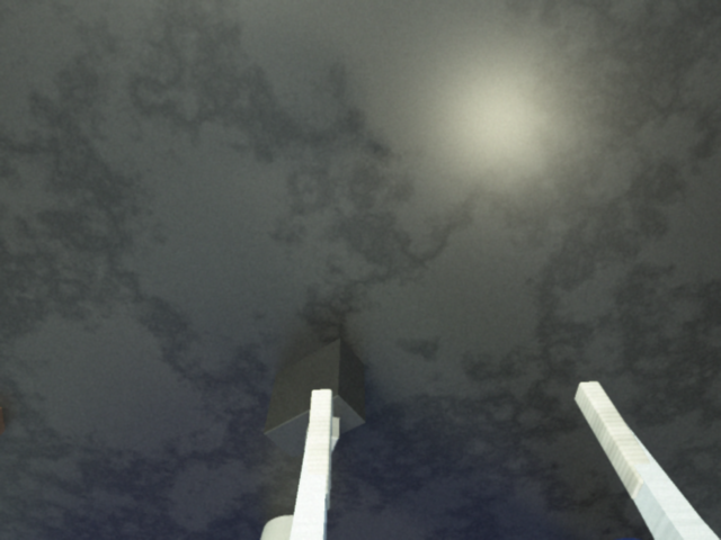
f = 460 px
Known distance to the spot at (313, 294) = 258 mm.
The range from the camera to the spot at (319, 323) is 268 mm.
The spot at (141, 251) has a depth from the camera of 243 mm.
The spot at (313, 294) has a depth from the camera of 258 mm.
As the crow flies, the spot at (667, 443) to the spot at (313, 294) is 277 mm.
